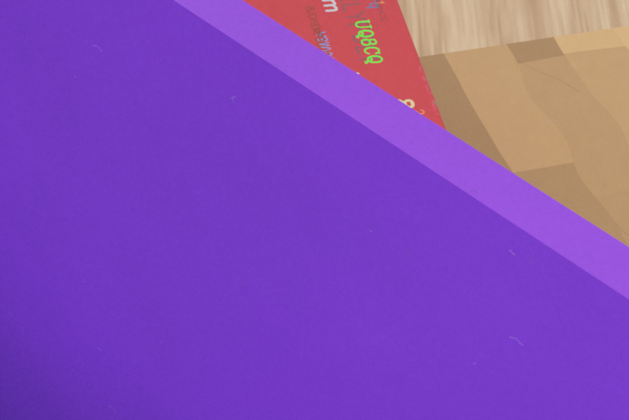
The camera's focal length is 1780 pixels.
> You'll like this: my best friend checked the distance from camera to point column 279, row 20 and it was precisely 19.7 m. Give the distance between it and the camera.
I think there's been a mix-up: it looks like 19.7 inches, not 19.7 m.
